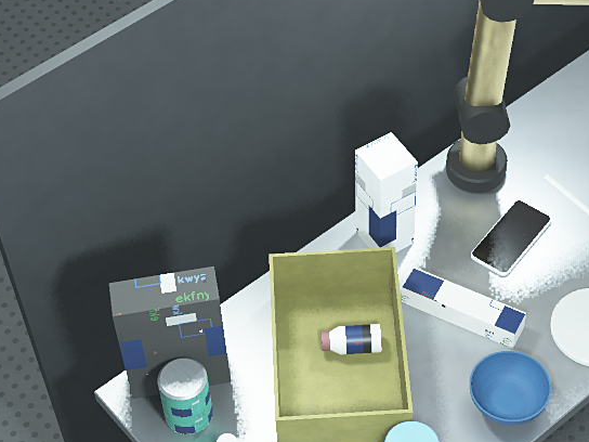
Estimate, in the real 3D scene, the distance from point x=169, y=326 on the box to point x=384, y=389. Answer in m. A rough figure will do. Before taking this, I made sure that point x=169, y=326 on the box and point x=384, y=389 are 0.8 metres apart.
0.8 metres
